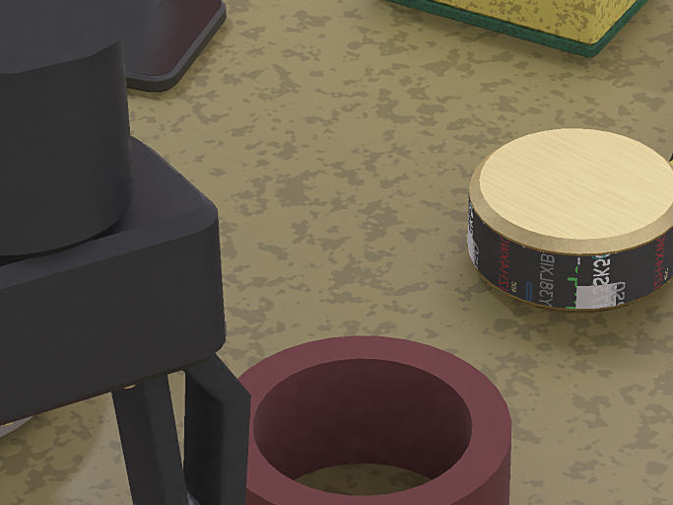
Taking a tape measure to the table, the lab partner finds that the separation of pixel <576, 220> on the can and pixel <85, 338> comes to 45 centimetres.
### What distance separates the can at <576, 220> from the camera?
120 centimetres.

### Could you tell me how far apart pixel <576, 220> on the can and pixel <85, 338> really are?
45 centimetres.

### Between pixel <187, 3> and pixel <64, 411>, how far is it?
28 centimetres.

